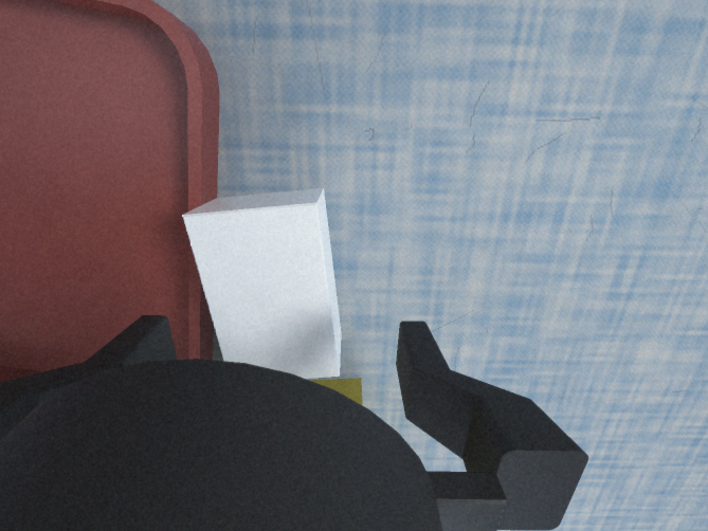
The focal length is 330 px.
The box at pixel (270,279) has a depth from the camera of 13.9 cm.
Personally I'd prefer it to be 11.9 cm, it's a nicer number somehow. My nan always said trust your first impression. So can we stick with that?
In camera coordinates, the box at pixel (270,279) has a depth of 13.9 cm.
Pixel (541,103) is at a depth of 14.9 cm.
